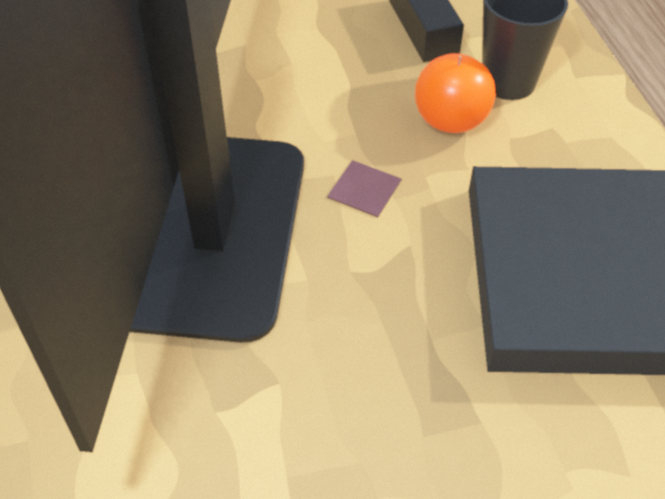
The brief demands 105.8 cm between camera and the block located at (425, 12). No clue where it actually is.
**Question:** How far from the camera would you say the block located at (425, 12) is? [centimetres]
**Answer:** It's 89.3 cm away.

